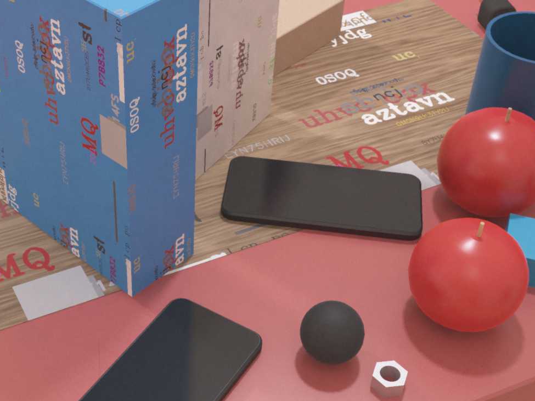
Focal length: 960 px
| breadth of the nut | 1.9 cm. |
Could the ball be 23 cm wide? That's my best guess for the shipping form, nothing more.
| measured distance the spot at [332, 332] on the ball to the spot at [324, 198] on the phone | 15.8 cm. |
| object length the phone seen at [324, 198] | 14.5 cm. |
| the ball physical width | 3.9 cm. |
